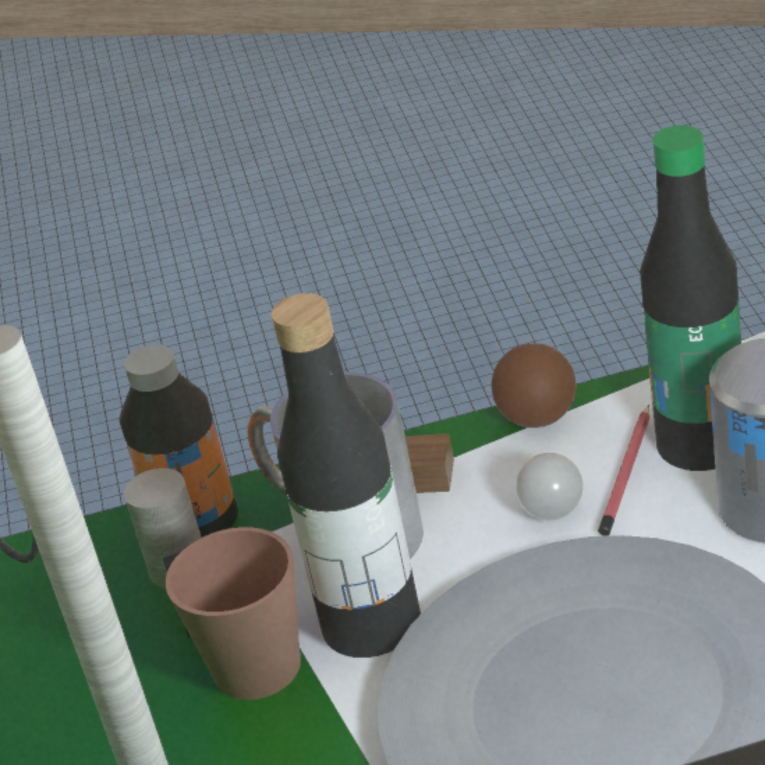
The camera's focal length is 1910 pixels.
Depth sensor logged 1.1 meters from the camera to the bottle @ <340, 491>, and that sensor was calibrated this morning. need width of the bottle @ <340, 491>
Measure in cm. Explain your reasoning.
Distance from the camera = 110.0 cm, as given
Edges: (286, 487), (389, 462)
Size in pixels = sqrt((389 - 286)^2 + (487 - 462)^2) = 106 px
True size = distance from the camera * size in pixels / focal length = 110.0 * 106 / 1910 = 6.1 cm
